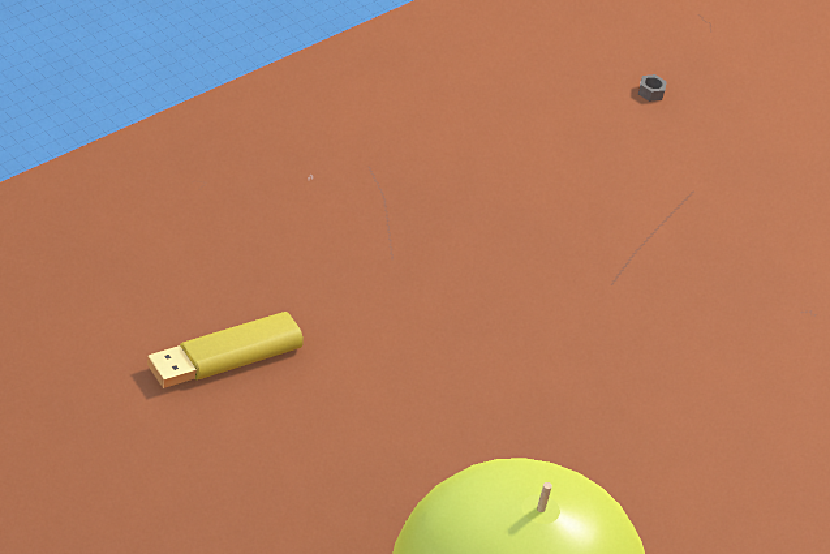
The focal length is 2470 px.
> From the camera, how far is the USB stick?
0.811 m.
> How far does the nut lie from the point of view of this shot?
0.952 m.
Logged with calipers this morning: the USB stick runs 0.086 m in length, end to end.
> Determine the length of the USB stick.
0.086 m.
